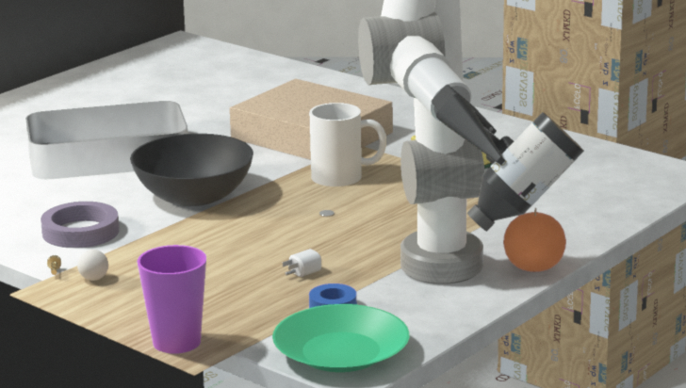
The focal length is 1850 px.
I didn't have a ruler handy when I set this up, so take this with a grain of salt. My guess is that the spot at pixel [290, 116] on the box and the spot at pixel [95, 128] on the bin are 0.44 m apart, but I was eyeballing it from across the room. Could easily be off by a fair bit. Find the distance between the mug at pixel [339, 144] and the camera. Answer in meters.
Approximately 2.63 m
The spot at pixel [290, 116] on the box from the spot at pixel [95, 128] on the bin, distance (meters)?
Approximately 0.31 m
